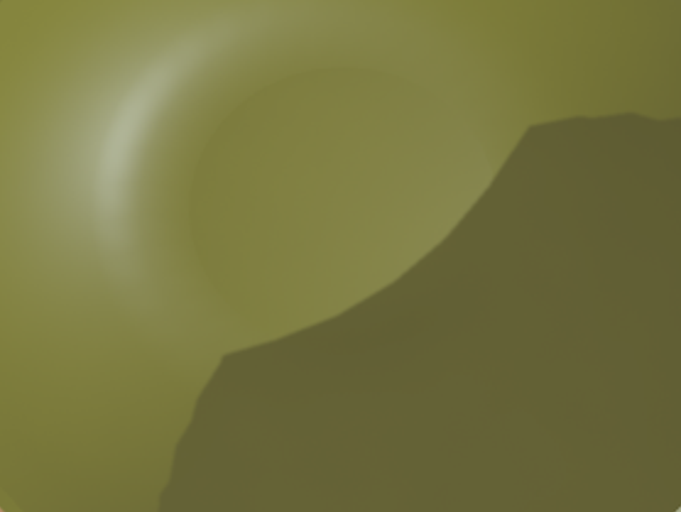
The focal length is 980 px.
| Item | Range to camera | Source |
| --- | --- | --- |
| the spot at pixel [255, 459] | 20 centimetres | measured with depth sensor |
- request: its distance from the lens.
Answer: 20 centimetres
